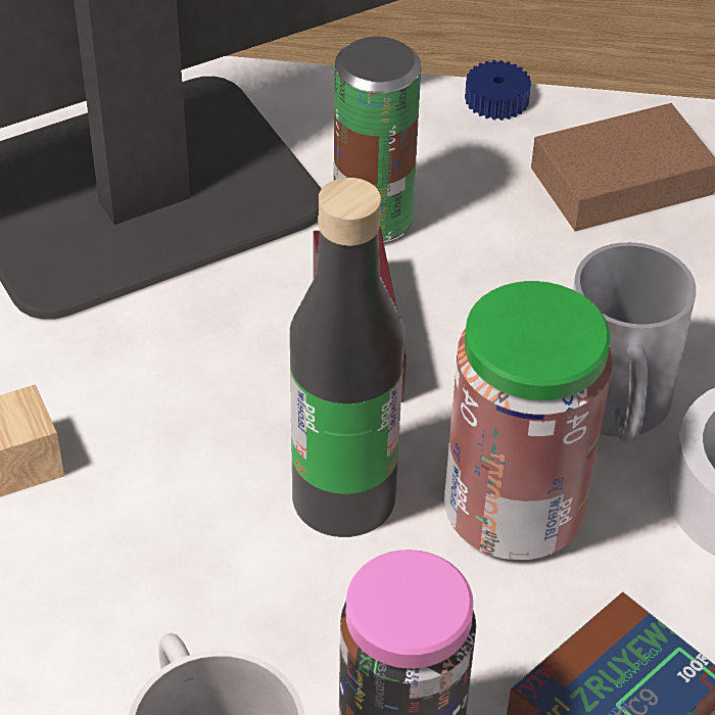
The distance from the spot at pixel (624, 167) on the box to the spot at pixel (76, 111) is 0.387 meters.
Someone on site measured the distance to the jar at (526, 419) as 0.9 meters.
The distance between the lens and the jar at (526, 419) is 0.9 meters.
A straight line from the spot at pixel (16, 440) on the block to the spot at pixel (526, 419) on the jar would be 0.295 meters long.
